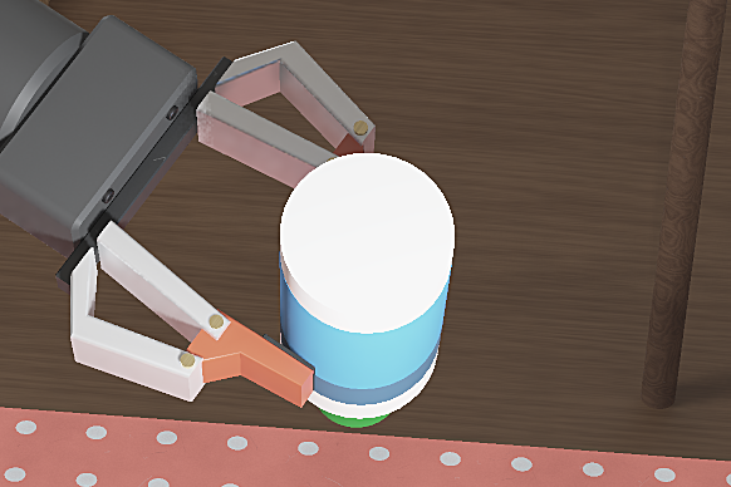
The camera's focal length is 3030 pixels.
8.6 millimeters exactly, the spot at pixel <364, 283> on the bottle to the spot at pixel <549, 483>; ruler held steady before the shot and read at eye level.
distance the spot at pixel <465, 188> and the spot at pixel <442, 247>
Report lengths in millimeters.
Around 1813 millimeters.

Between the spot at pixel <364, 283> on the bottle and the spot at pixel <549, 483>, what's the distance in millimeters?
It looks closer to 578 millimeters, so I'd double-check that 8.6 millimeters.

